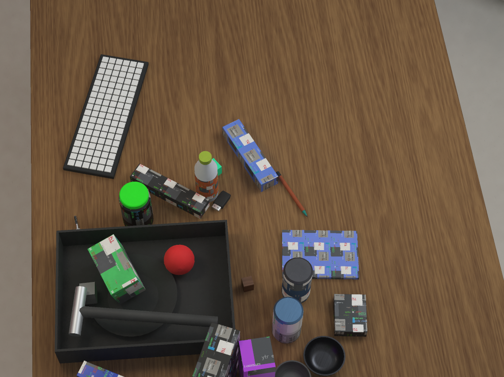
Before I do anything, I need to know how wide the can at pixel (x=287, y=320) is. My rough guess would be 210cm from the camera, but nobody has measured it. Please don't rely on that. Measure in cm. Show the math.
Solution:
Depth ≈ 228.1 cm
Opposite edges: (273, 319), (302, 321)
Apparent size = √((302 − 273)² + (321 − 319)²) = 29 px
Focal length ≈ 1050 px
Physical size = depth × apparent size ÷ focal length = 228.1 × 29 ÷ 1050 = 6.3 cm
